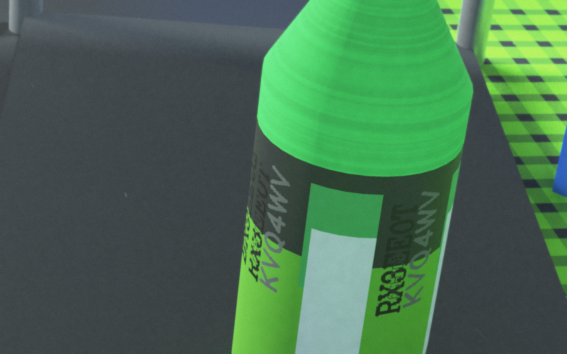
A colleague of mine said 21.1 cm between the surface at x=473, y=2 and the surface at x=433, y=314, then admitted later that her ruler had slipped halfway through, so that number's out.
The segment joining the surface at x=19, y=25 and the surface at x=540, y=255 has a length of 31.2 cm.
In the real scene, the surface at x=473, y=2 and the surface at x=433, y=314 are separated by 26.2 cm, point to point.
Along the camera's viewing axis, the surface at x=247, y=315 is 52 cm out.
